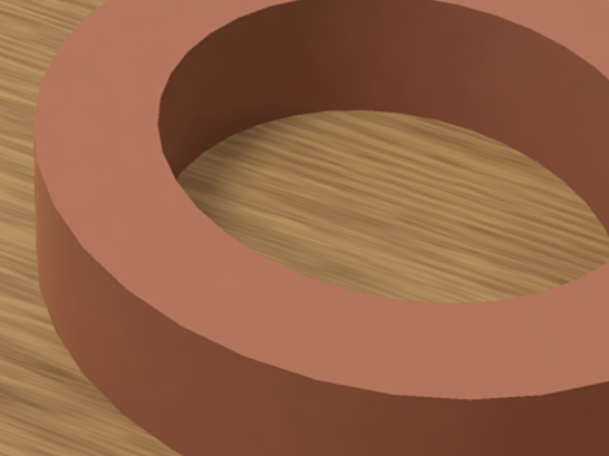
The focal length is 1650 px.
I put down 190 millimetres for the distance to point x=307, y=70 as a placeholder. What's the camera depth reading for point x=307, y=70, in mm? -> 285 millimetres.
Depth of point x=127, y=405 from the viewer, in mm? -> 230 millimetres.
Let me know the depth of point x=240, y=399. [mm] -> 214 millimetres.
